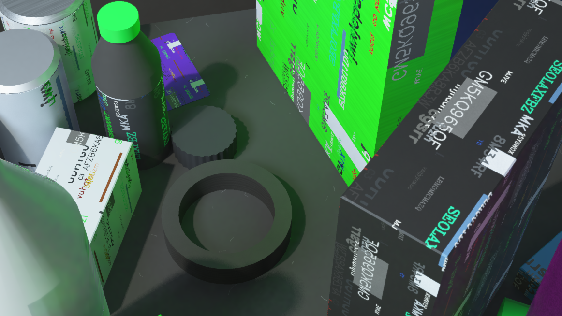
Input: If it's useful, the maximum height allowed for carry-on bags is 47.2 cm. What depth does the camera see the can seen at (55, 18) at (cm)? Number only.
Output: 75.8
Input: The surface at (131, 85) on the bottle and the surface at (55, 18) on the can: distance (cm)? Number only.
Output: 9.7
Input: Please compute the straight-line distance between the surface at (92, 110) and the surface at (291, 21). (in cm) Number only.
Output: 19.9
